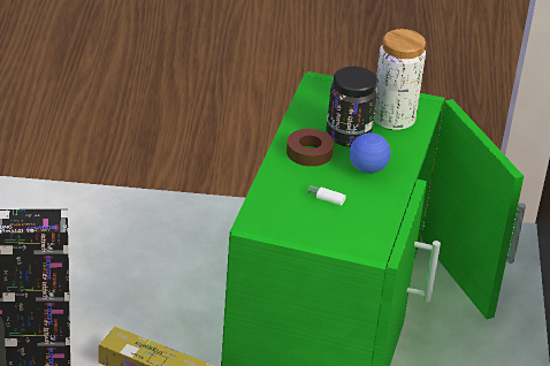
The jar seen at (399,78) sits 2.28 metres from the camera.
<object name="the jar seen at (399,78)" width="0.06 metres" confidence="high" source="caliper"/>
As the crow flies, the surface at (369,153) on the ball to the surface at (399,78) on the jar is 0.13 metres.
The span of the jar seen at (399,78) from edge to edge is 0.06 metres.
